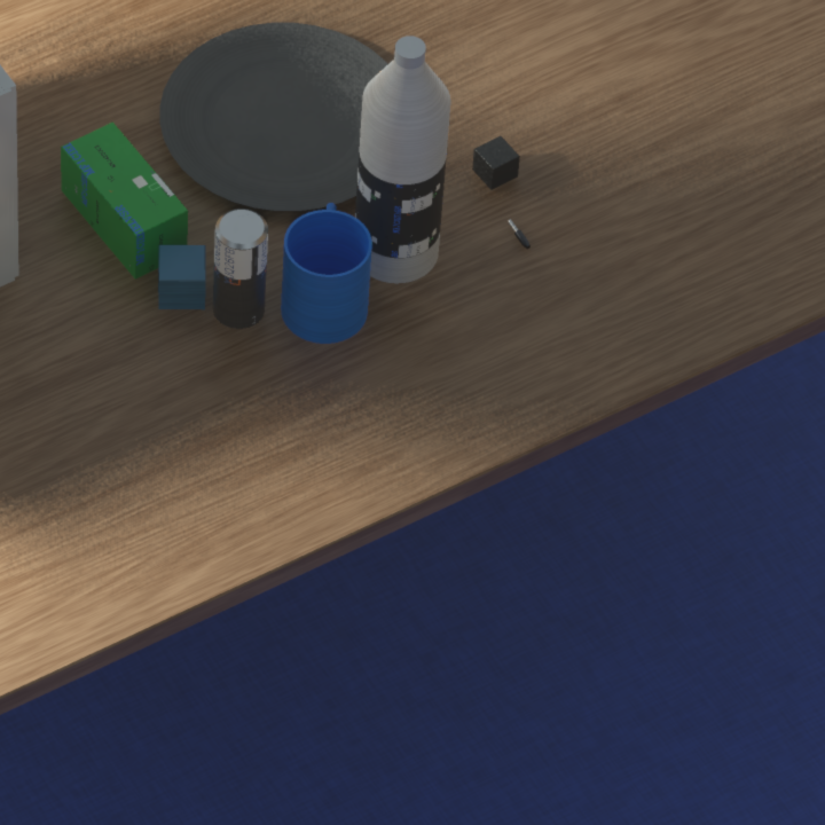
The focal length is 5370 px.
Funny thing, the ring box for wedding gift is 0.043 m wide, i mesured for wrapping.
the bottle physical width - 0.09 m
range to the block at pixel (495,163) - 5.56 m
